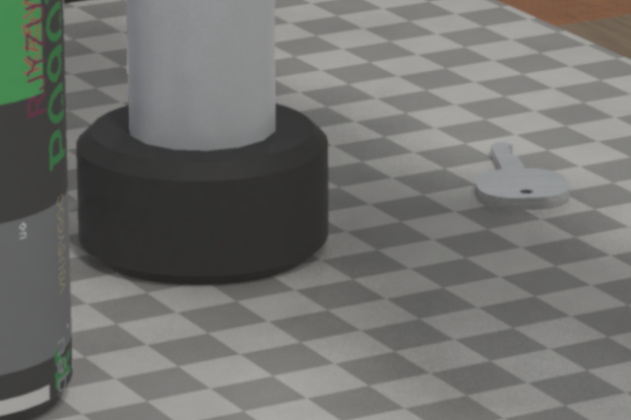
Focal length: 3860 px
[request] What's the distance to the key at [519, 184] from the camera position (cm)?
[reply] 111.7 centimetres
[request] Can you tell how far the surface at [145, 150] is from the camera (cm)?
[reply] 104.6 centimetres
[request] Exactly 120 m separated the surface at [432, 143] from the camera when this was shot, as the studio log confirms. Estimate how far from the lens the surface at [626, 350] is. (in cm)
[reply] 99.8 centimetres
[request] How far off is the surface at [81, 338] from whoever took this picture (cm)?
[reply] 100.8 centimetres
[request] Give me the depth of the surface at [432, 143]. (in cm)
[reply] About 116.6 centimetres, going by the photo. Is 120 m a typo?
